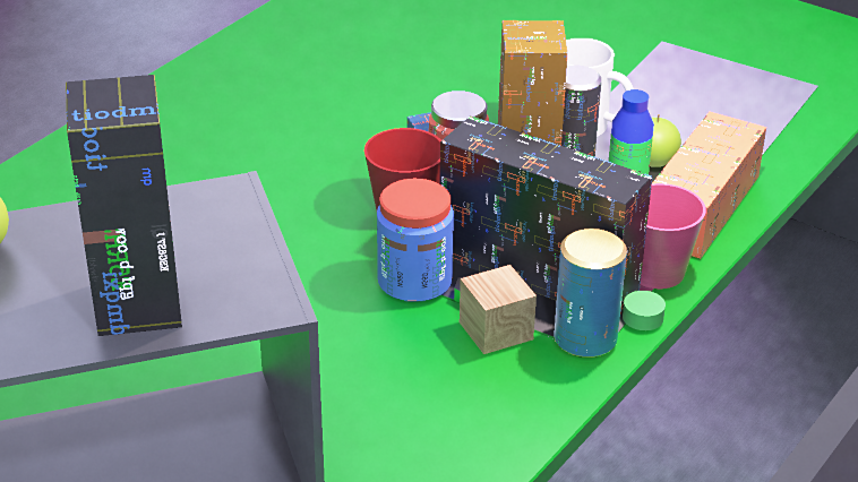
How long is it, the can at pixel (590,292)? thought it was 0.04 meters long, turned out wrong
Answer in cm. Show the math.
Depth ≈ 166.2 cm
Opposite edges: (584, 357), (595, 228)
Size in pixels = √((595 − 584)² + (357 − 228)²) = 129 px
Focal length ≈ 1640 px
Physical size = depth × size in pixels / focal length = 166.2 × 129 / 1640 = 13.1 cm
